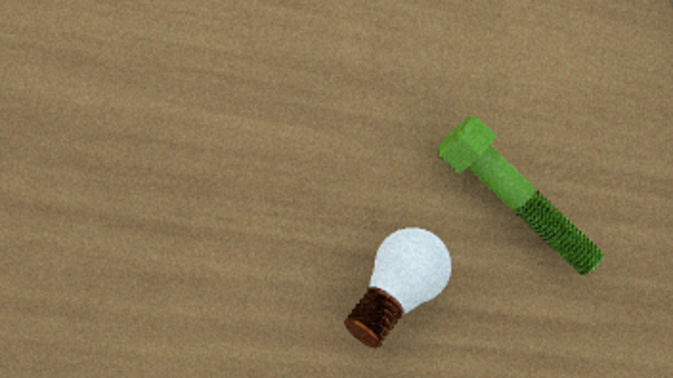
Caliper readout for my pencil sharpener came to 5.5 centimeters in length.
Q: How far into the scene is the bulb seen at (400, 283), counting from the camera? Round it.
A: approx. 23 centimeters
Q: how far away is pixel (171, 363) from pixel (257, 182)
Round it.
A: approx. 6 centimeters
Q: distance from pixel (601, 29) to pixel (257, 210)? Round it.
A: approx. 14 centimeters
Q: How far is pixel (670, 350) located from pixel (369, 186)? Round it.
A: approx. 11 centimeters
